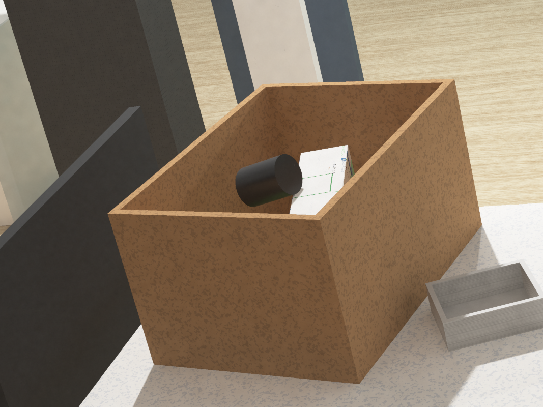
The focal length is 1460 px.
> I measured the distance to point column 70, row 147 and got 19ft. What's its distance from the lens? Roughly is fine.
19ft.
